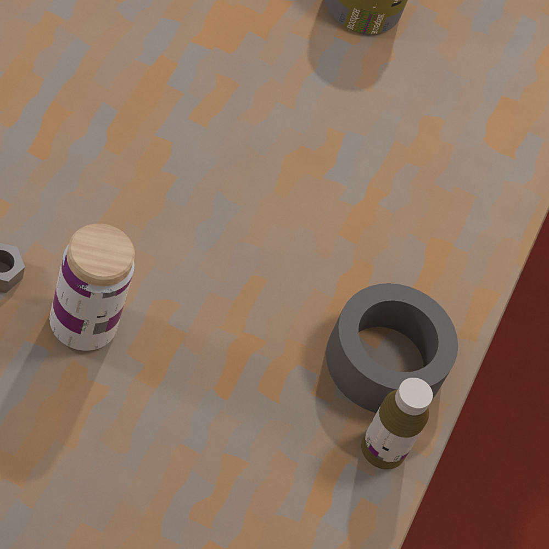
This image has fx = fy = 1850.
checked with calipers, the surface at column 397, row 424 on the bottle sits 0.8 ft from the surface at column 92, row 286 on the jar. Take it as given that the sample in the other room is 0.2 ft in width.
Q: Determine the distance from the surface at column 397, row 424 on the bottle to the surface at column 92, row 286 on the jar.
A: 0.8 ft.
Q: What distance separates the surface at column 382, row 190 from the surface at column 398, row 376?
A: 0.7 ft.
